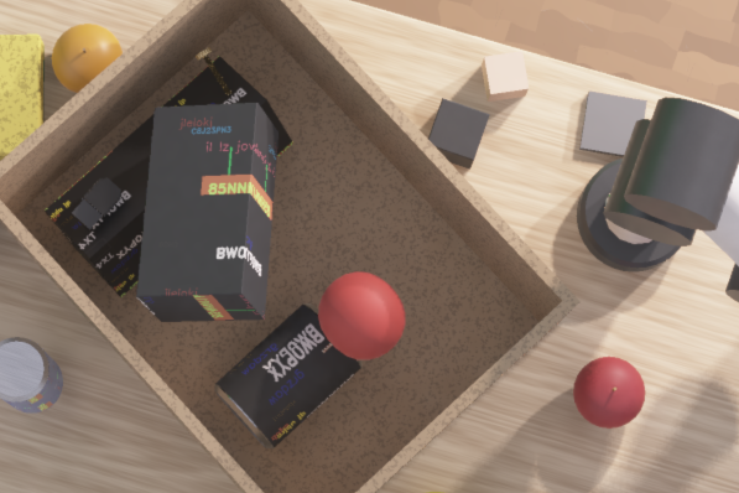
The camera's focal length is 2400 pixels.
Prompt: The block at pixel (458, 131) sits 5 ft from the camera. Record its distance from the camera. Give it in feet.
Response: 5 ft

